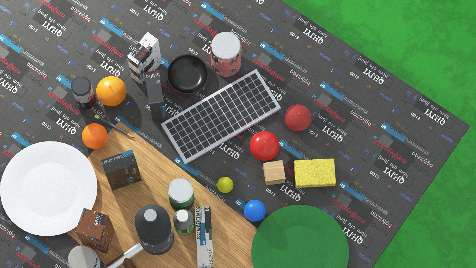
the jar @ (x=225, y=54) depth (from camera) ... 3.6 m.
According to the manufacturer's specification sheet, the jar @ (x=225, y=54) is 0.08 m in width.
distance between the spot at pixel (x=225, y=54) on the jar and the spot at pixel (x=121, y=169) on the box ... 0.41 m.
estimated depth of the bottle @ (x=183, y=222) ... 3.5 m.
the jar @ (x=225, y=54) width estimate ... 0.08 m.
